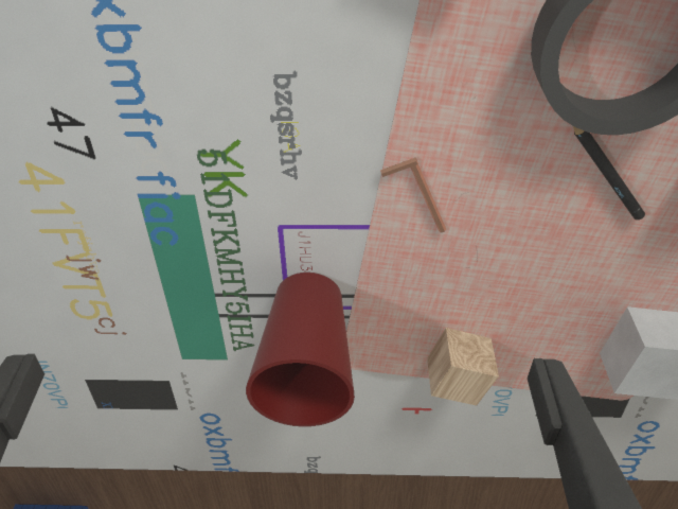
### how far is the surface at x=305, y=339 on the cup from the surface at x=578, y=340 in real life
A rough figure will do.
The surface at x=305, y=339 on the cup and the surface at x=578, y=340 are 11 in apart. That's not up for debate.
11 in.

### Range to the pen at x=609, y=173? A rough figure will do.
18 in.

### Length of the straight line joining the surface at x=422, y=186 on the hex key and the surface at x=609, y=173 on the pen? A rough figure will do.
5 in.

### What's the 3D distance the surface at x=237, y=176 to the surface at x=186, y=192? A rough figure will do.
2 in.

